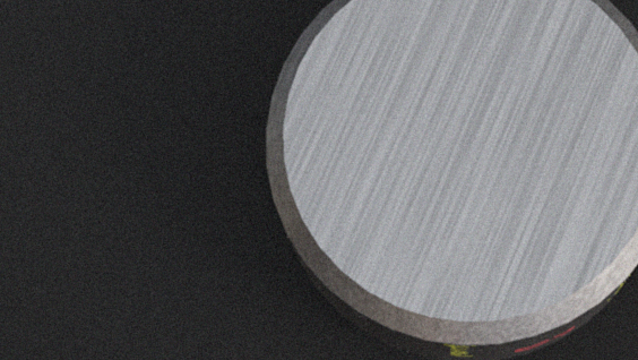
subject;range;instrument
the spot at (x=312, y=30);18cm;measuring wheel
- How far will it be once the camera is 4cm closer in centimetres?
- 14cm
